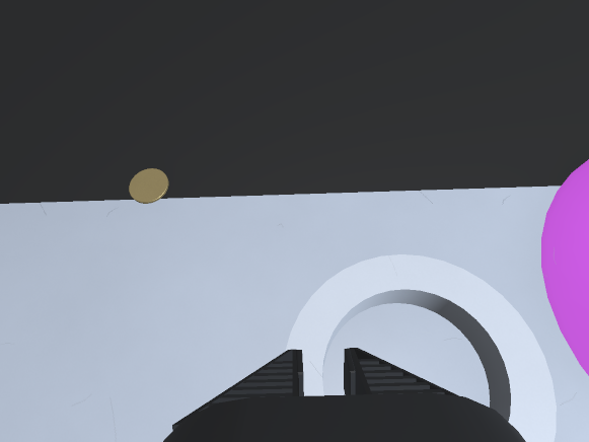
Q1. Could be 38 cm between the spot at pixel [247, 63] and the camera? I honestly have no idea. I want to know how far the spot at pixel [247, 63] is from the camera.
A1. 29.3 cm

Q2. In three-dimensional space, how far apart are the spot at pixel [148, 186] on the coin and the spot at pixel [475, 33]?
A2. 24.2 cm

